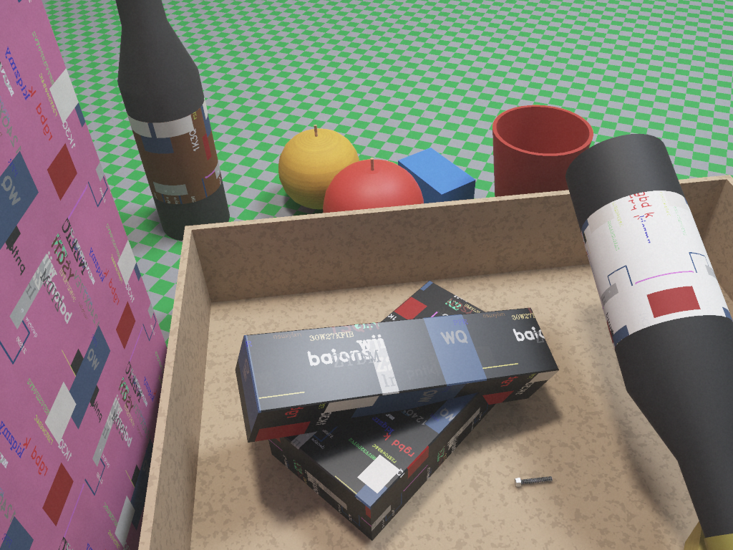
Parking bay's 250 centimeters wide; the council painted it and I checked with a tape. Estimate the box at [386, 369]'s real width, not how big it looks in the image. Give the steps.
Distance from the camera ≈ 37.4 cm
Opposite edges: (389, 321), (403, 409)
Apparent size = √((403 − 389)² + (409 − 321)²) = 89 px
Focal length ≈ 650 px
Real size = distance from the camera × apparent size ÷ focal length = 37.4 × 89 ÷ 650 = 5.1 cm
